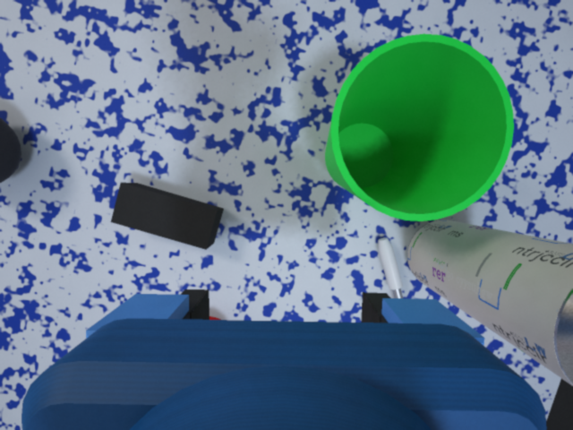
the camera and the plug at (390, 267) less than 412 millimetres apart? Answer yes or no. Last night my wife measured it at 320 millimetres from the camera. Yes
